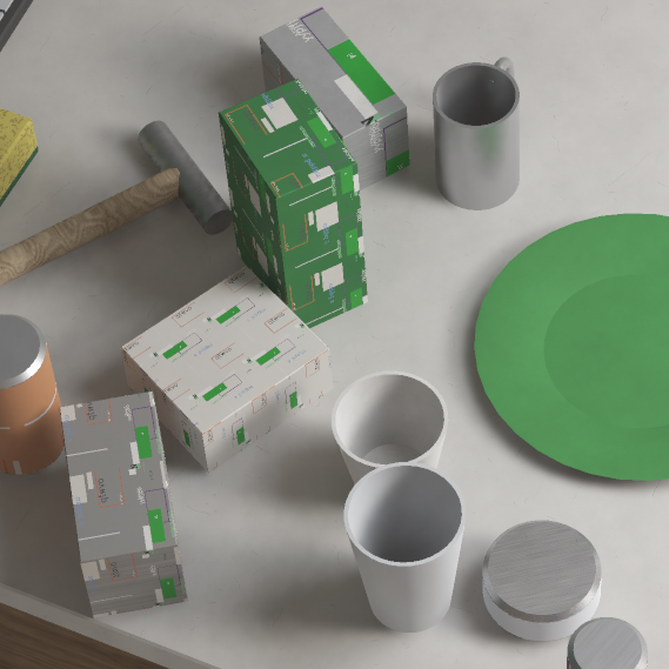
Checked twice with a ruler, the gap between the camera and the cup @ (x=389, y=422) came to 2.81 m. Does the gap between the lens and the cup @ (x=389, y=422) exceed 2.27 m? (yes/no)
Yes.
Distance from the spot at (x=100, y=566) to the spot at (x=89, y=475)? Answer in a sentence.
A straight line from the spot at (x=89, y=475) to the spot at (x=100, y=566) would be 0.1 m long.
